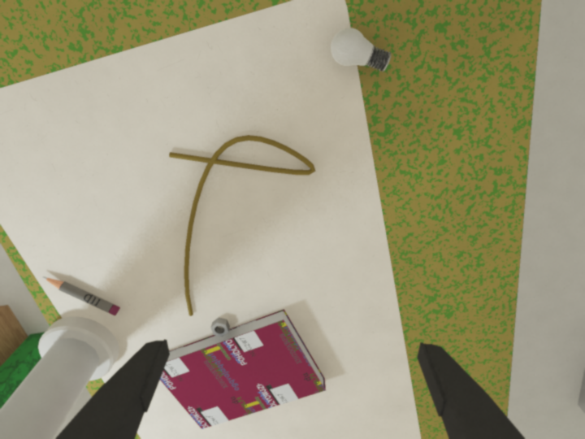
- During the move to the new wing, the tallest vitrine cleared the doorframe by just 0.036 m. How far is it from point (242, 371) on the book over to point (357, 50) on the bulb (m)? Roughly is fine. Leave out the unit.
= 0.38
